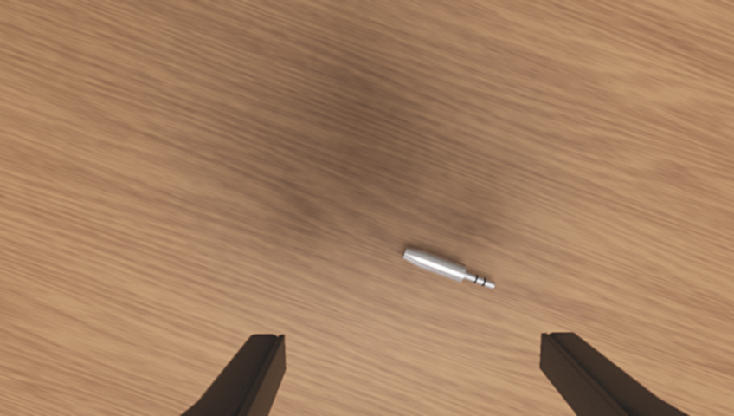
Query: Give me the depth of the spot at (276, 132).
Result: 16.2 cm
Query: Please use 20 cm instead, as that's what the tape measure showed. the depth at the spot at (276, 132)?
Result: 20 cm
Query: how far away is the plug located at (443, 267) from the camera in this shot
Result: 19.6 cm
